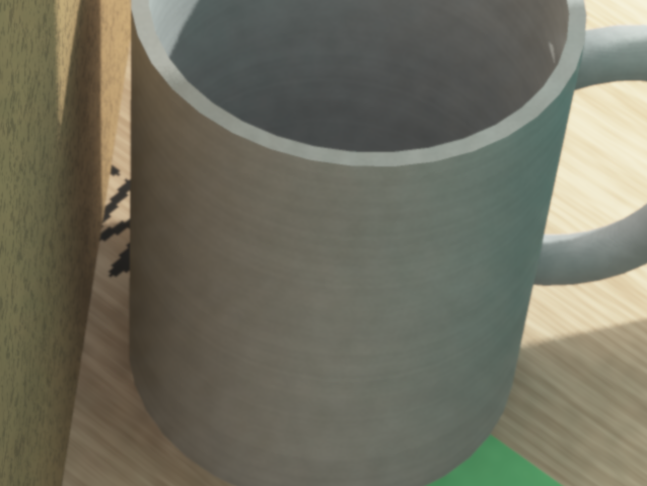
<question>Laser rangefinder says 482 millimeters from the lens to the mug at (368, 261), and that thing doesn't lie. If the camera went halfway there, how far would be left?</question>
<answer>241 millimeters</answer>
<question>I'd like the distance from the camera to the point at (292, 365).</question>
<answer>510 millimeters</answer>
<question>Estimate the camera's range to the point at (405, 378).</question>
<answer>516 millimeters</answer>
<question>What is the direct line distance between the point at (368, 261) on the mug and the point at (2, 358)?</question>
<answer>99 millimeters</answer>
